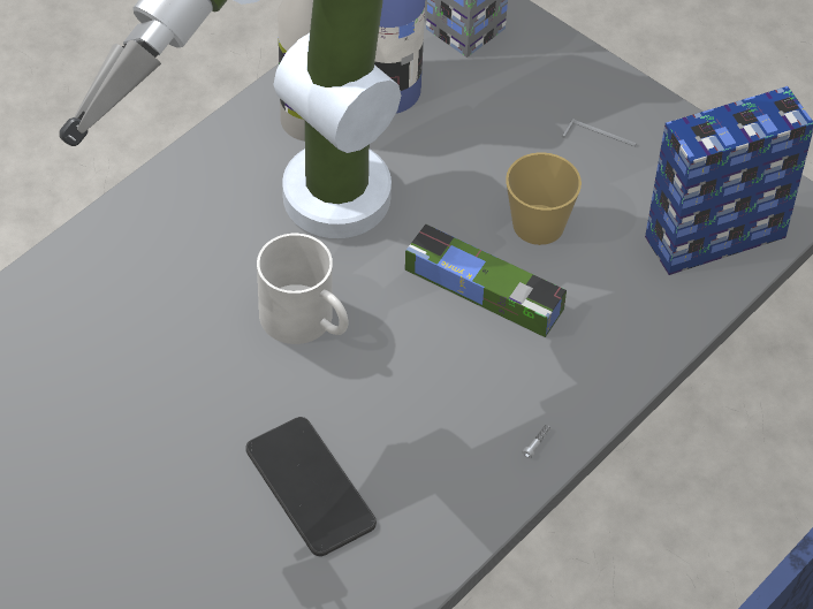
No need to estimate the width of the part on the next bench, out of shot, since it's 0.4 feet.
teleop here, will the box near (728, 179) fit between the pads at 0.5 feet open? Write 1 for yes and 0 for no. 0
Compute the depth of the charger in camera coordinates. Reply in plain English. It's roughly 6.8 feet from the lens.
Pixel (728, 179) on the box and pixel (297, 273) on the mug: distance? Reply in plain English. Just about 1.6 feet.
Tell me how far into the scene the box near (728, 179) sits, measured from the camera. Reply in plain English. Maybe 7.7 feet.
